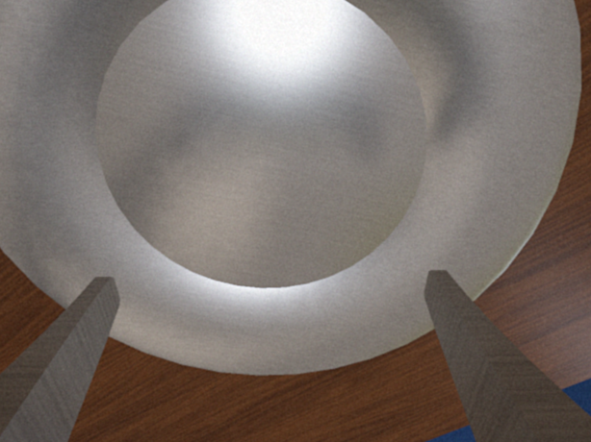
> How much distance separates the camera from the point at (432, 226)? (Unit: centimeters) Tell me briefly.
18.6 cm.
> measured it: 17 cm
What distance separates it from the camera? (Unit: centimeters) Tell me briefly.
It's 17 cm away.
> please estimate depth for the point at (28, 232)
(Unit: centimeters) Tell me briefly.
That's 16.1 cm.
